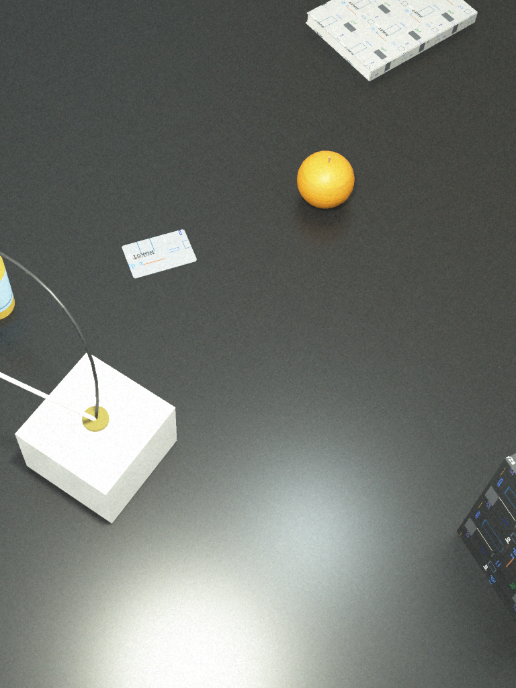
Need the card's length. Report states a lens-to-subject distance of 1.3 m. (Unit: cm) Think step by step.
Depth ~ 130.0 cm (from the question)
Endpoints: (127, 262), (190, 244)
Size in the image = sqrt((190 - 127)**2 + (262 - 244)**2) = 66 px
Focal length ~ 990 px
Physical size = depth * size in the image / focal length = 130.0 * 66 / 990 = 8.7 cm
